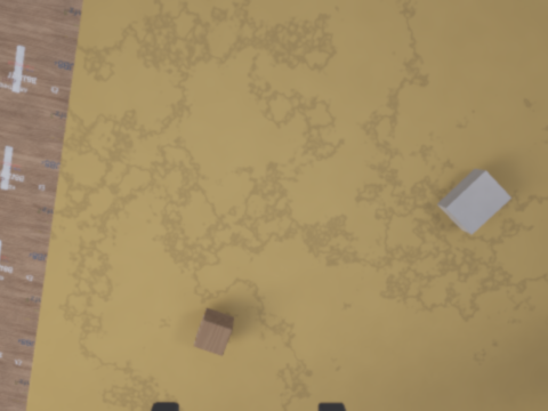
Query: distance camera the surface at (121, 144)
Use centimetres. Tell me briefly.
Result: About 40.5 cm from the camera.
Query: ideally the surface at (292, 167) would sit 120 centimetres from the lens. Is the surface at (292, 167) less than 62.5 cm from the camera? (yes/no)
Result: yes
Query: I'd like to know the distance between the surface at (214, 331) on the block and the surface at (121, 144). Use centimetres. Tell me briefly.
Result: Roughly 19.2 cm in a straight line.
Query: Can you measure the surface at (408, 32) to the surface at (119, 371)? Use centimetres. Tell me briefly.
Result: 42.2 cm or so.
